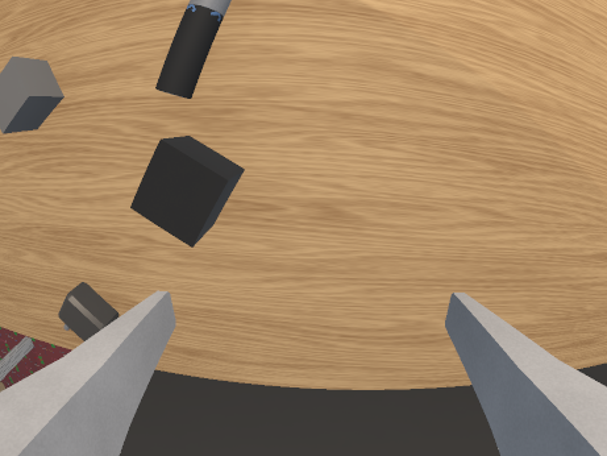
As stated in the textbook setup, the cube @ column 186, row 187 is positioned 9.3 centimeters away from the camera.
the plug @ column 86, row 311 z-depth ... 11.9 centimeters
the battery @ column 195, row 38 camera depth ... 9 centimeters
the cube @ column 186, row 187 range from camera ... 9.3 centimeters
